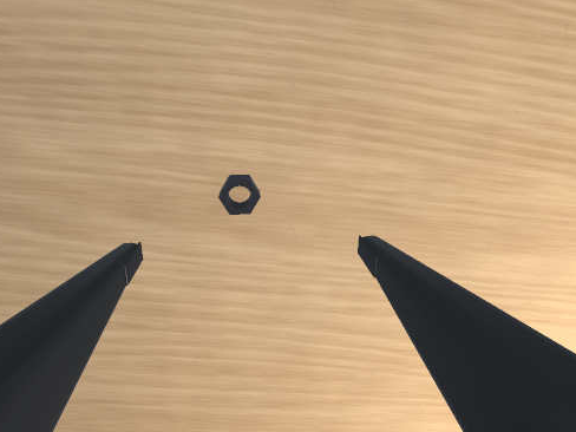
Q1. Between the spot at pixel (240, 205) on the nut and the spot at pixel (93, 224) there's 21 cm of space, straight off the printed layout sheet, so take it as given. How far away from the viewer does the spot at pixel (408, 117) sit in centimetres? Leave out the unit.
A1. 49

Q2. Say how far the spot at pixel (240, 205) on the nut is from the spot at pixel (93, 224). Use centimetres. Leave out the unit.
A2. 21

